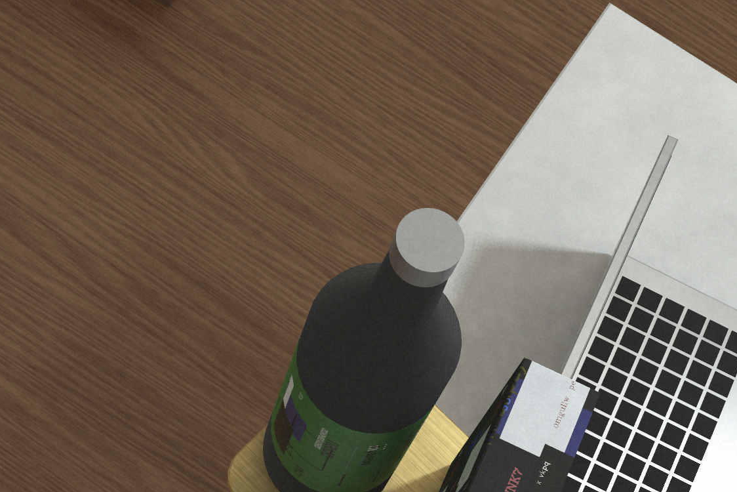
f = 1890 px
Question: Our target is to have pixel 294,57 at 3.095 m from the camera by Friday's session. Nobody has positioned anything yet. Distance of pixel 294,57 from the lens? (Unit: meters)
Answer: 2.61 m

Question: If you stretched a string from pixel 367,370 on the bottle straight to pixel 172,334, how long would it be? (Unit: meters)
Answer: 1.559 m

